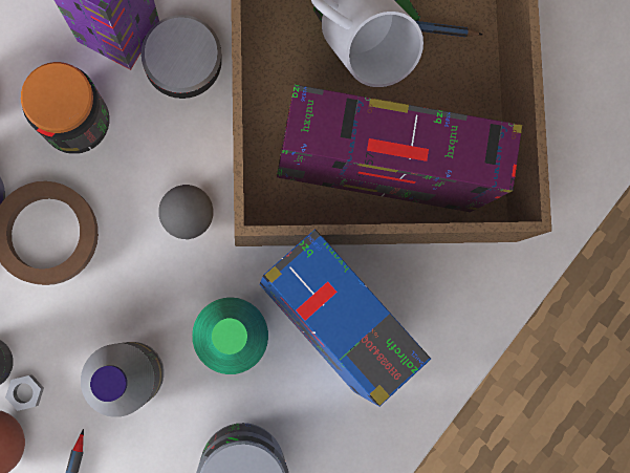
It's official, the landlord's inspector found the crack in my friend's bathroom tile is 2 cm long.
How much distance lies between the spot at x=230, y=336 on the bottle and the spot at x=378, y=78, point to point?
approximately 31.5 cm

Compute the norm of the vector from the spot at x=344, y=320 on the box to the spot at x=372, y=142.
approximately 16.4 cm

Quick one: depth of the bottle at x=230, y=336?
approximately 82.9 cm

